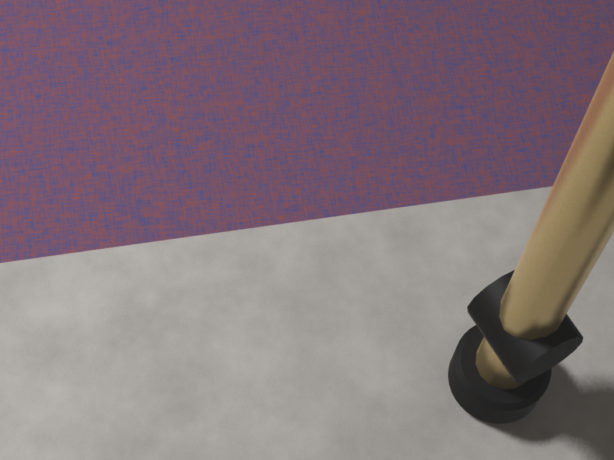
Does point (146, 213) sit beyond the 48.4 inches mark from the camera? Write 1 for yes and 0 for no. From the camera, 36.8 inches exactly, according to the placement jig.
0.

